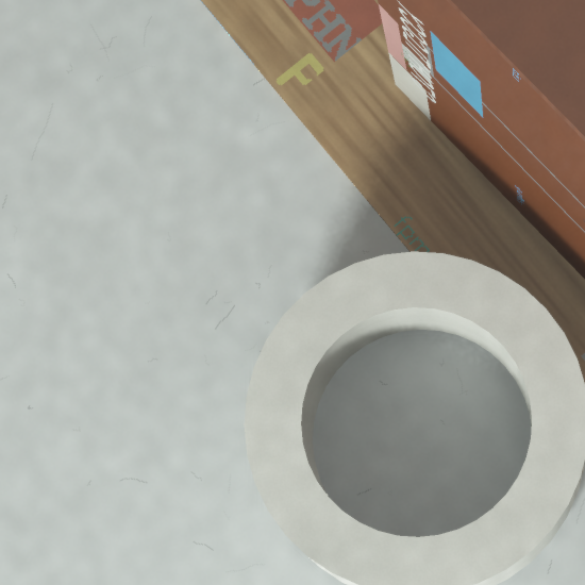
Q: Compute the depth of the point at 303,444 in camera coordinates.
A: 930 mm
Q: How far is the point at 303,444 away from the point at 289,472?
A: 11 mm
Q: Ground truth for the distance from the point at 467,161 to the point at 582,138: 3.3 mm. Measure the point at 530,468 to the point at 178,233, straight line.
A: 160 mm
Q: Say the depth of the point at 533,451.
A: 921 mm
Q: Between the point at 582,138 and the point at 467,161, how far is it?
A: That 3.3 mm doesn't fit this picture. I'd estimate 212 mm.
